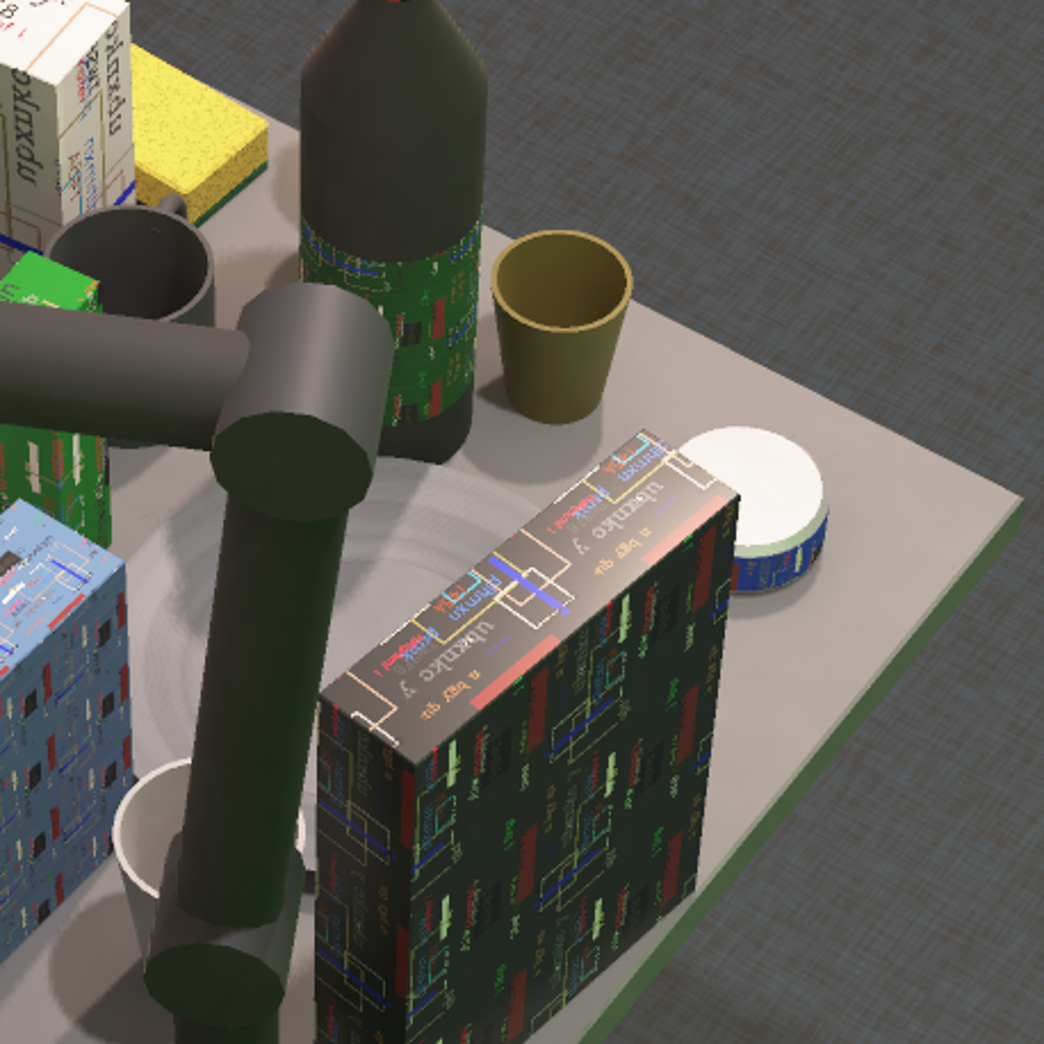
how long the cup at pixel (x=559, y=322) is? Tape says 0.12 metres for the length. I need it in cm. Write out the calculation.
True span = 12.0 cm, as given
Answer: 12.0 cm
